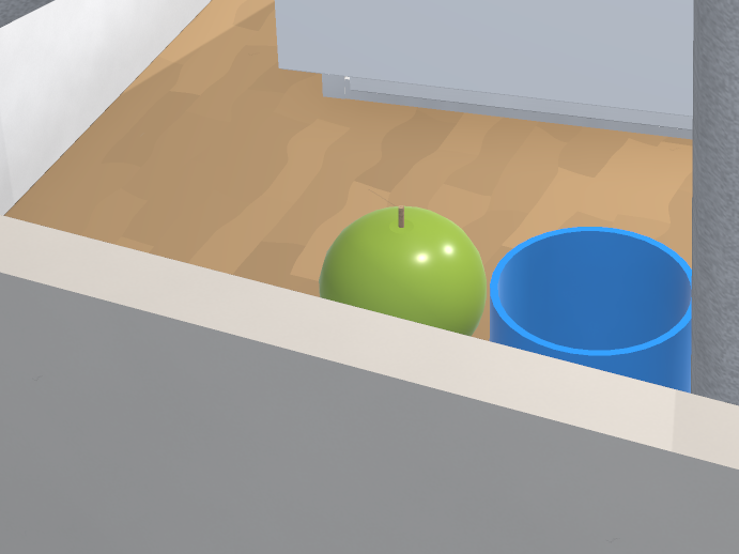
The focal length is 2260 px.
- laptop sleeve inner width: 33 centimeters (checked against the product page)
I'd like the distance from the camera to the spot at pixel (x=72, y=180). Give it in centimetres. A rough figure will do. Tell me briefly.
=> Maybe 111 centimeters.
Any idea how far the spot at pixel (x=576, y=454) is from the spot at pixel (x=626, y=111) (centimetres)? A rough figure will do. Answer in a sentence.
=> The distance is about 62 centimeters.
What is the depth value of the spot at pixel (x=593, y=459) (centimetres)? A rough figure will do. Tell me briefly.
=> 50 centimeters.
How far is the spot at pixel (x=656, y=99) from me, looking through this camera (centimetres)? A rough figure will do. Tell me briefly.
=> Maybe 96 centimeters.
